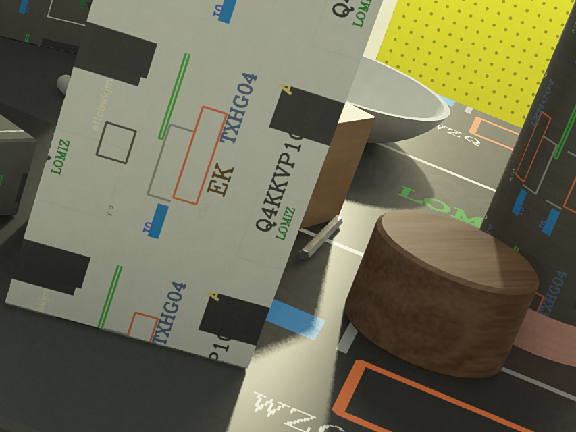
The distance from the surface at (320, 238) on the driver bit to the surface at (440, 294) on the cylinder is 88 millimetres.
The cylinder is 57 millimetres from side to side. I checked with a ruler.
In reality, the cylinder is 57 millimetres wide.
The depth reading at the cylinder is 444 millimetres.
